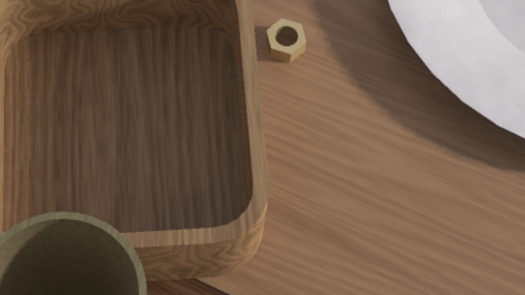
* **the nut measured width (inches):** 0.9
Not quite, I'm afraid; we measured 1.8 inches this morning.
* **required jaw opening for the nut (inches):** 1.8
